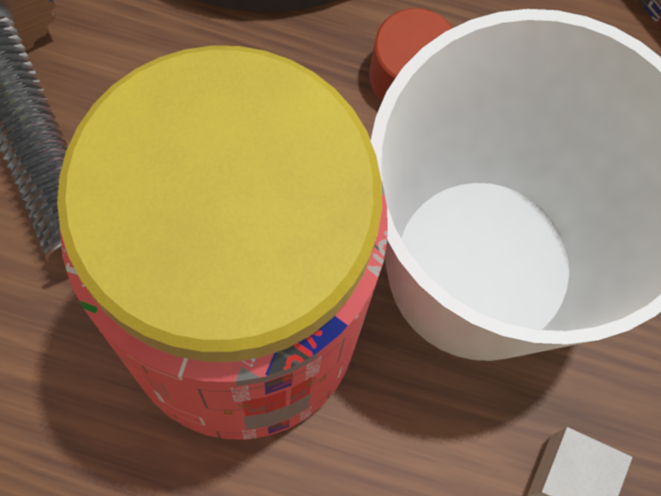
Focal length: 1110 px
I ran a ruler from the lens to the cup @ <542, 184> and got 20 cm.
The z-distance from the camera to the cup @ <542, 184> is 20 cm.
